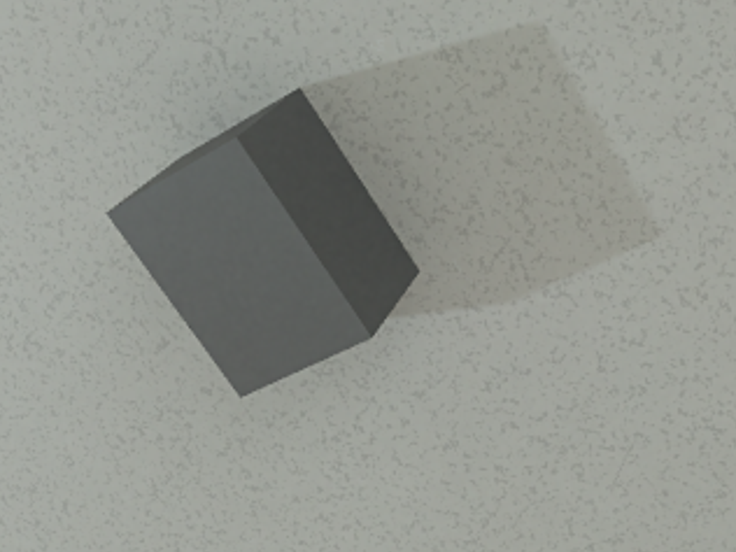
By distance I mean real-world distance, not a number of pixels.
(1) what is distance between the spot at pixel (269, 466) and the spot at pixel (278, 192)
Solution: The 3D distance between the spot at pixel (269, 466) and the spot at pixel (278, 192) comes to 0.095 m.
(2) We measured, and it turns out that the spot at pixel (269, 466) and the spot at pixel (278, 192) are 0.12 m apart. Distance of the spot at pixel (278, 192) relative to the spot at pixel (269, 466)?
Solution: The straight-line distance between the spot at pixel (269, 466) and the spot at pixel (278, 192) is 0.12 m.
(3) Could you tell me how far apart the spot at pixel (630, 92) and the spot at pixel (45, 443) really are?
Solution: From the spot at pixel (630, 92) to the spot at pixel (45, 443) it is 0.23 m.
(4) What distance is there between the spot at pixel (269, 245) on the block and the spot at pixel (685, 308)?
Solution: A straight line from the spot at pixel (269, 245) on the block to the spot at pixel (685, 308) would be 0.108 m long.
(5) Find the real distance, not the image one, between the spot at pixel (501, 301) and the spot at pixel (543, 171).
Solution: A string stretched from the spot at pixel (501, 301) to the spot at pixel (543, 171) would measure 0.041 m.
